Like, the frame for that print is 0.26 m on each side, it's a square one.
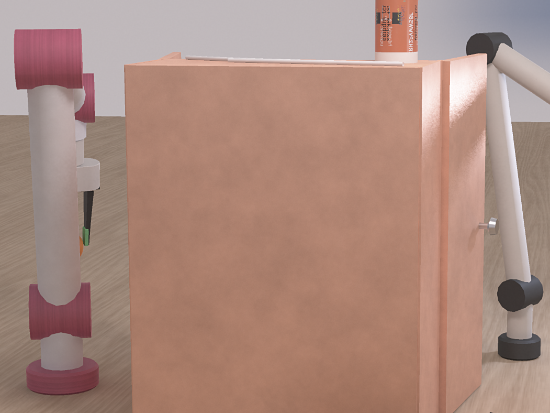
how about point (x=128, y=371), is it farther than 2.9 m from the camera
no
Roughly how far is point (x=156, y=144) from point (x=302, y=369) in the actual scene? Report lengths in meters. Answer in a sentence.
As the crow flies, point (x=156, y=144) to point (x=302, y=369) is 0.37 m.
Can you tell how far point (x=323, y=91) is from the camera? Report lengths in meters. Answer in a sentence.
Relative to the camera, point (x=323, y=91) sits at a depth of 1.84 m.
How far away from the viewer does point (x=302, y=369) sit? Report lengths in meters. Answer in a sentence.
The depth at point (x=302, y=369) is 1.91 m.
